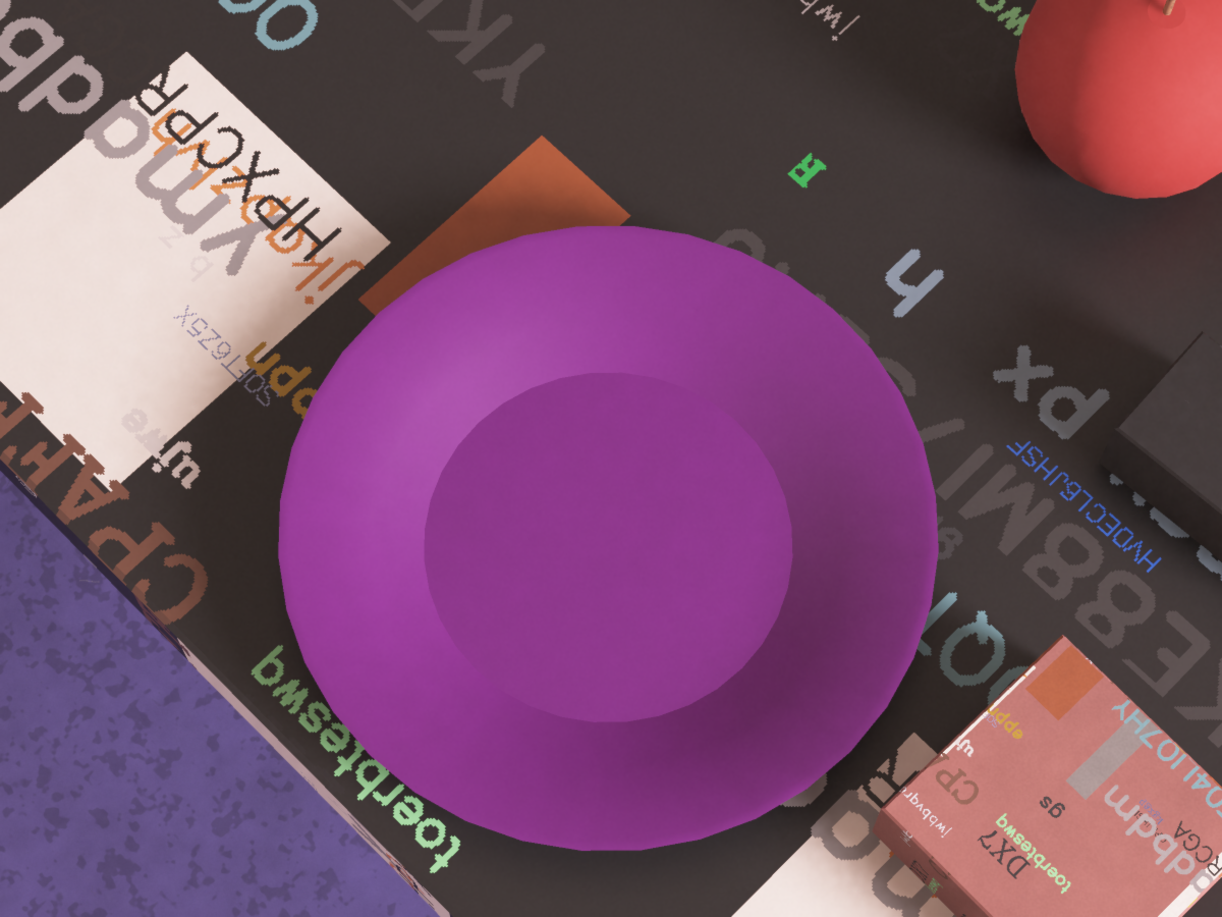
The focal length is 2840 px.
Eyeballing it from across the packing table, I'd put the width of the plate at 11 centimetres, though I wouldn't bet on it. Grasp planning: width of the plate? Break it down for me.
Depth ≈ 83.9 cm
Edges: (279, 538), (937, 538)
Apparent span = 937 - 279 = 658 px
Physical span = depth * apparent span / focal length = 83.9 * 658 / 2840 = 19.4 cm
